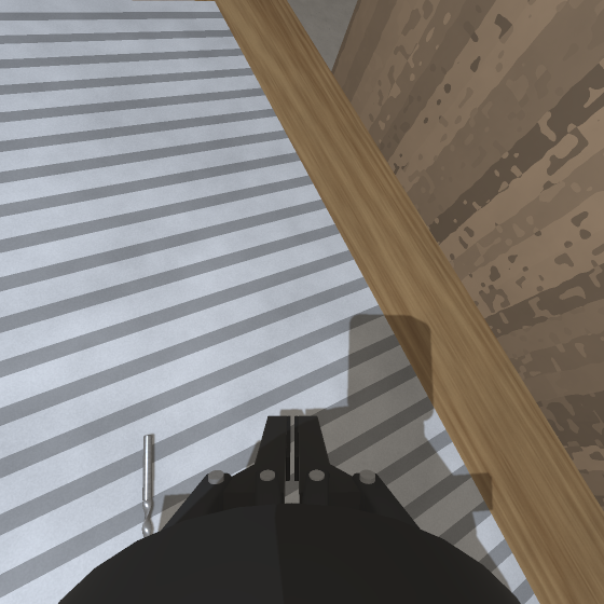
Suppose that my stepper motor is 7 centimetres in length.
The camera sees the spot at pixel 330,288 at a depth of 21 centimetres.
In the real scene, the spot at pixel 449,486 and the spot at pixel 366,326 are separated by 9.1 centimetres, point to point.
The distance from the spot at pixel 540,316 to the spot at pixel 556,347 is 4.8 centimetres.
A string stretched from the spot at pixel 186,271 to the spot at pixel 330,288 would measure 7.9 centimetres.
